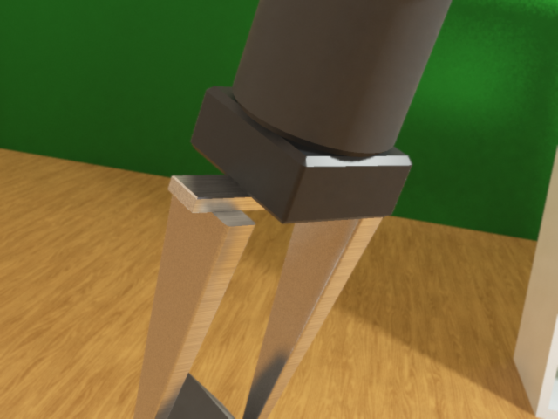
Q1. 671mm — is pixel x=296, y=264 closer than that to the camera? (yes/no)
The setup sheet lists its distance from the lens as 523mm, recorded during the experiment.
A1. yes

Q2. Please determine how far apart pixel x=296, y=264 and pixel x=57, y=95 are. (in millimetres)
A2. 3898mm

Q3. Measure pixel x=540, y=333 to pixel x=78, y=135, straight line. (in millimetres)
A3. 2612mm

